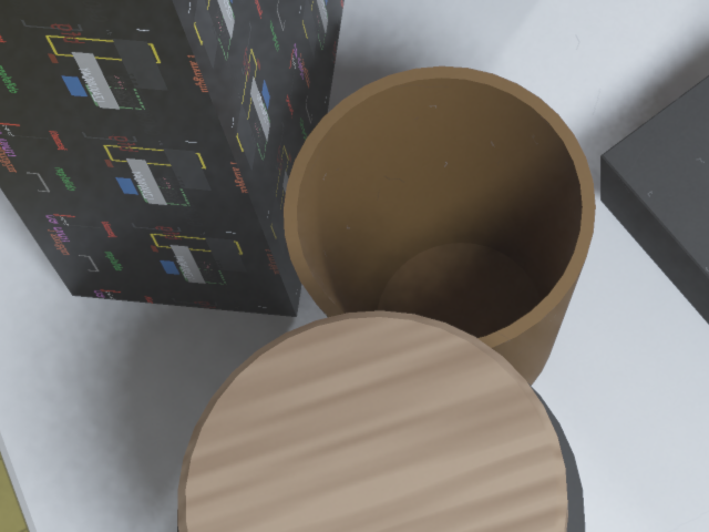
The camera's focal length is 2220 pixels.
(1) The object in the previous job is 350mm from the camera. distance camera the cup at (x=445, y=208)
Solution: I'd say 565mm.
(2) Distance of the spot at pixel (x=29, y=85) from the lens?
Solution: I'd estimate 460mm.
